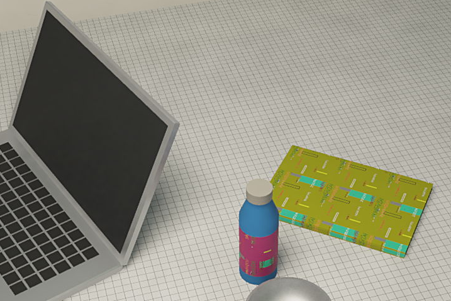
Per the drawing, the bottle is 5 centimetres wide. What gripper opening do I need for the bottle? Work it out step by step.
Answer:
Real size: about 5.0 cm (as stated)
There's nothing to calculate: the width is 5.0 cm.
